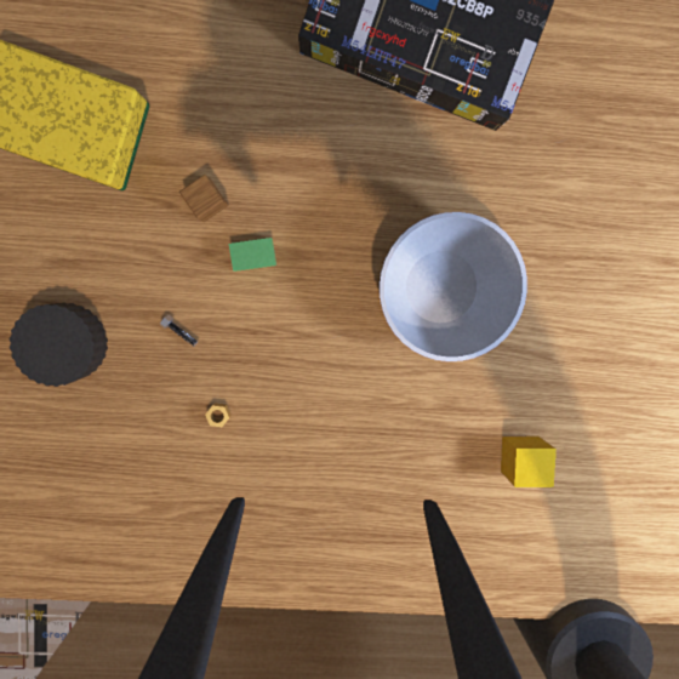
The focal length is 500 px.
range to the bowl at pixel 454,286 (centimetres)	38.1
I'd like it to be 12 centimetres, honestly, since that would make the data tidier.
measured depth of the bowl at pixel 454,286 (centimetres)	38.1
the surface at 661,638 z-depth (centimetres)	82.9
